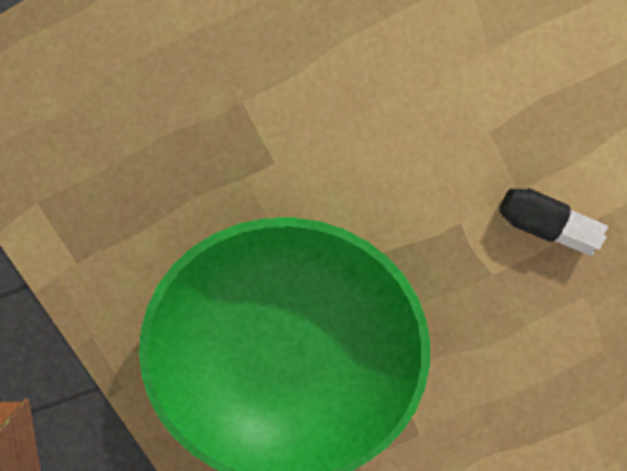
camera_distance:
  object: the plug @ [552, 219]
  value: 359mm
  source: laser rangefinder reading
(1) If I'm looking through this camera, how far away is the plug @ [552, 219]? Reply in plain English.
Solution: The range from the camera to the plug @ [552, 219] is 359mm.
